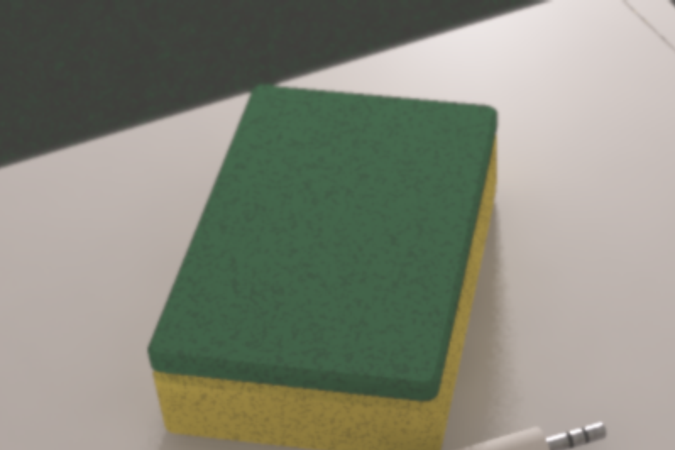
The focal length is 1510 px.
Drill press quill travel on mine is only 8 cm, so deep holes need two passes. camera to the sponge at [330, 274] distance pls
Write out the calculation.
Physical span ≈ 6.2 cm
Endpoints: (187, 252), (475, 285)
Span in pixels = √((475 − 187)² + (285 − 252)²) = 290 px
Depth = focal length × physical span ÷ span in pixels = 1510 × 6.2 ÷ 290 = 32.3 cm
